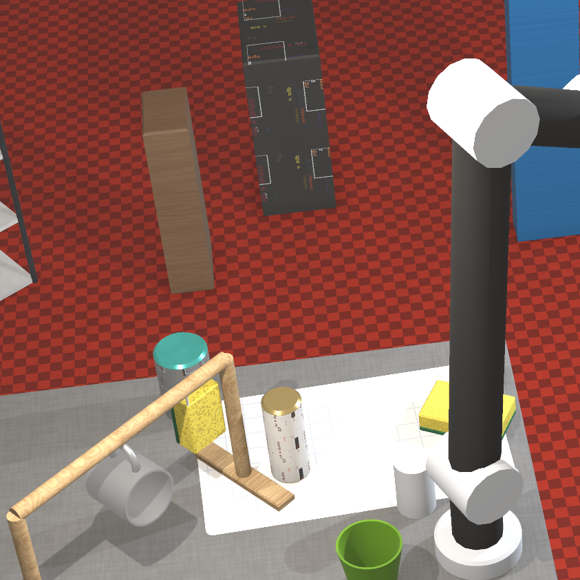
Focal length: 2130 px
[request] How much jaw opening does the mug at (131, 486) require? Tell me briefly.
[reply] The mug at (131, 486): about 0.1 metres.
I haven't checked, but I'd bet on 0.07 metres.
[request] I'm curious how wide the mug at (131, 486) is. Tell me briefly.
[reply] My estimate is 0.1 metres.
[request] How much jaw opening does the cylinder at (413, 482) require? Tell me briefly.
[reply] My estimate is 0.05 metres.
